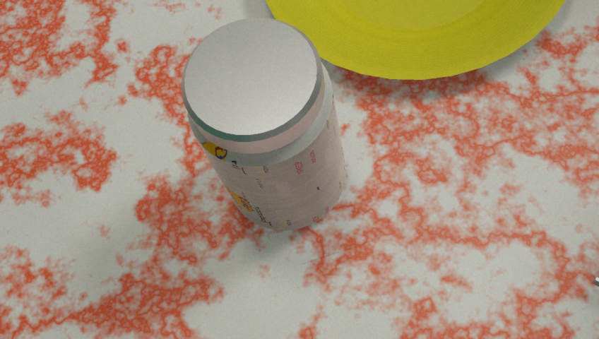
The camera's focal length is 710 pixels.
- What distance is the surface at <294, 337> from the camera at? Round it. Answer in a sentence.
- It's 35 cm away.
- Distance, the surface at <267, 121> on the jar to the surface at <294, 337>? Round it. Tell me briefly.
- Just about 12 cm.
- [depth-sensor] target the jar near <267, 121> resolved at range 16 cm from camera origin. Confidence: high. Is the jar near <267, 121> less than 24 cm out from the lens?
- yes
